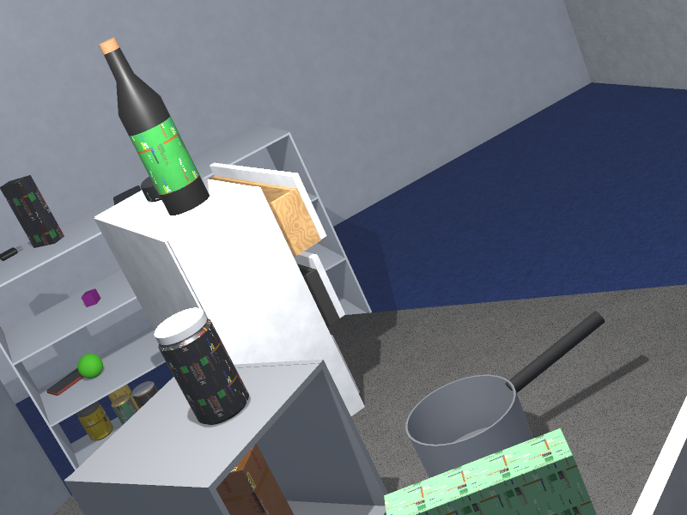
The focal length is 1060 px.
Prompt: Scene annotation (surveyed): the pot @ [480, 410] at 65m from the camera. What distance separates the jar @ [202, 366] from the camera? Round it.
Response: 1.4m

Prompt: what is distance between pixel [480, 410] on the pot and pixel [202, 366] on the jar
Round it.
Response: 0.5m

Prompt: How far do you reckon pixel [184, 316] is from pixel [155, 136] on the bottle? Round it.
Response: 0.4m

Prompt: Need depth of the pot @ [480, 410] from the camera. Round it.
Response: That 65m doesn't fit this picture. I'd estimate 1.6m.

